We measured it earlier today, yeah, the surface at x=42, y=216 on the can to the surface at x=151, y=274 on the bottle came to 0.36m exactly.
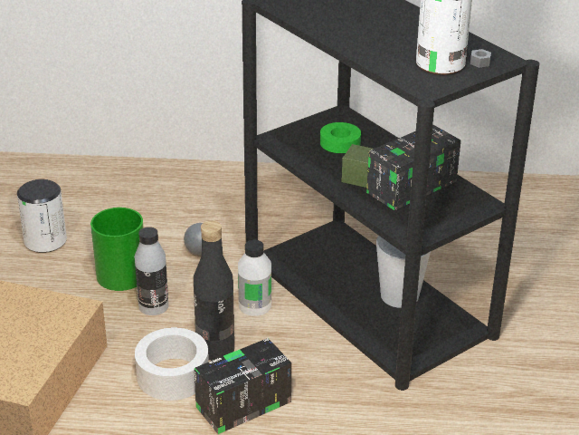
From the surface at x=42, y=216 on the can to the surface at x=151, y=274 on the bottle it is 0.36m.
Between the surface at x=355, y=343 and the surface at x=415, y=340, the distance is 0.13m.
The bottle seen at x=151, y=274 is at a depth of 2.48m.
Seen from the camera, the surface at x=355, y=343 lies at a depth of 2.45m.
